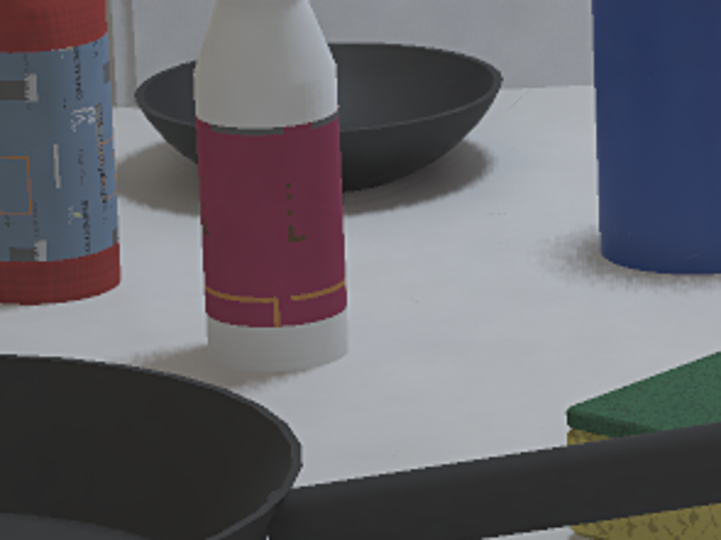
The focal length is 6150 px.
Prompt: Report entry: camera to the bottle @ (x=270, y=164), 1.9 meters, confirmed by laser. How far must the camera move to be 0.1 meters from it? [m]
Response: 1.8

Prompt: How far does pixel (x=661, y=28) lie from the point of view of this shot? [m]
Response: 1.98

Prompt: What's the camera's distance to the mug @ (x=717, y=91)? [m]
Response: 1.99

